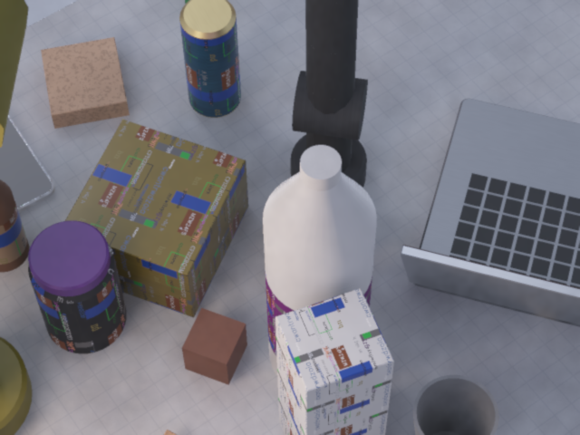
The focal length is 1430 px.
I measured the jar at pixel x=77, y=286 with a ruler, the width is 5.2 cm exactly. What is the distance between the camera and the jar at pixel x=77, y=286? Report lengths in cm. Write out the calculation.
Real size: about 5.2 cm (given)
Endpoints: (37, 300), (117, 274)
Size in pixels = sqrt((117 - 37)^2 + (300 - 274)^2) = 84 px
Distance = focal length * real size / size in pixels = 1430 * 5.2 / 84 = 88.5 cm
